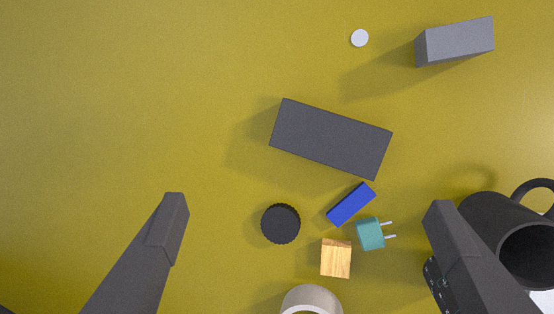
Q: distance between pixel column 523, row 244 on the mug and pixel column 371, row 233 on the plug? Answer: 16.6 centimeters
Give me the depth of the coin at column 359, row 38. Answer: 36.7 centimeters
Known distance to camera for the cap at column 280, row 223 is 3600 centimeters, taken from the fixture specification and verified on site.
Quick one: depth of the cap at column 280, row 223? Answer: Roughly 41.3 centimeters. The 3600 centimeters figure must have the wrong number or unit.
